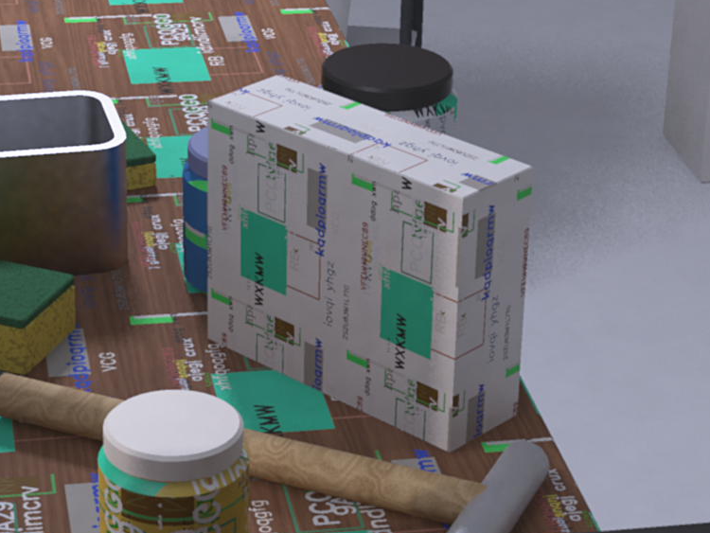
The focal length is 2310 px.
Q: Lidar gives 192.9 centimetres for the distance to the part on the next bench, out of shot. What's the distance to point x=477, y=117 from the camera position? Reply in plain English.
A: I'd say 390.5 centimetres.
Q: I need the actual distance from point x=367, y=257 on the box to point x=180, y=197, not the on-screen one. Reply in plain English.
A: Around 33.7 centimetres.
